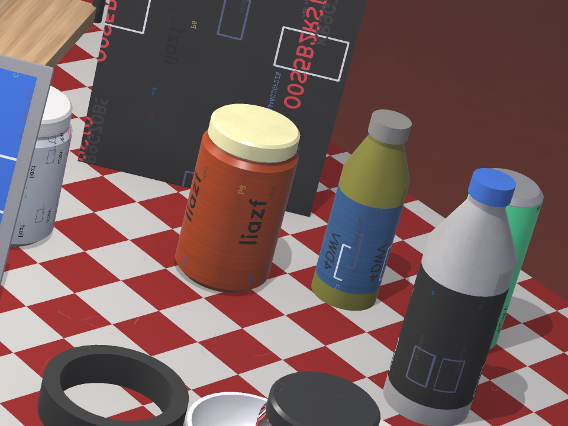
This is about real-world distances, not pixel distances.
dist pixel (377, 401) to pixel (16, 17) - 58 cm
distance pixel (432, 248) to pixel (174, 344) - 20 cm
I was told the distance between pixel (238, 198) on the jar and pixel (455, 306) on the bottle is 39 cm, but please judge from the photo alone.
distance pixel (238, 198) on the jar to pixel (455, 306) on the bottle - 19 cm
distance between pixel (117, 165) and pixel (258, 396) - 31 cm
